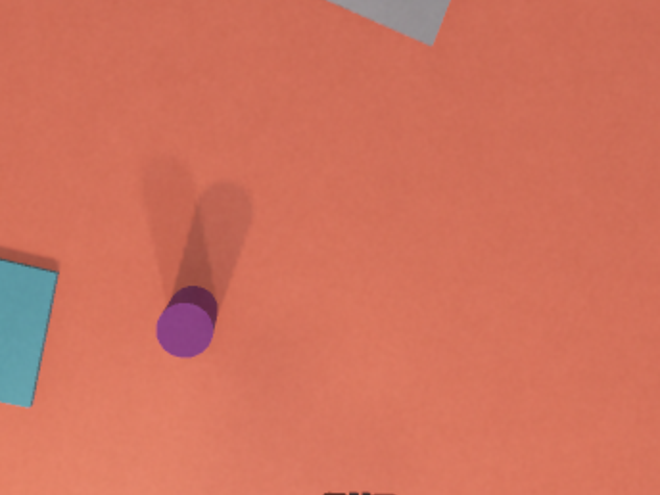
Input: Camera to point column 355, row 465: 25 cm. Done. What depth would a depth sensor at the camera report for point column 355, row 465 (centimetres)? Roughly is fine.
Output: 25 cm
